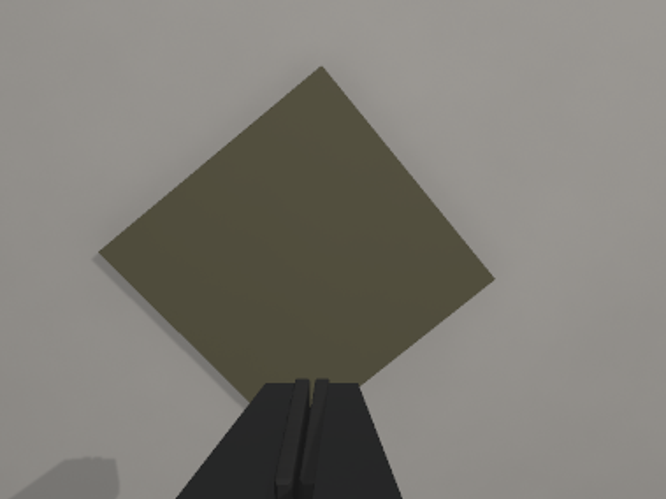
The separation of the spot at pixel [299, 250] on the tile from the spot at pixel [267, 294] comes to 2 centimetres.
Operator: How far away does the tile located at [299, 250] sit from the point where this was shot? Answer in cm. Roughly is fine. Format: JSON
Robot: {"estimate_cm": 22}
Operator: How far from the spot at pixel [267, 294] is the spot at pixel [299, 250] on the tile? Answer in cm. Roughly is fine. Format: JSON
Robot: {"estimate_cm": 2}
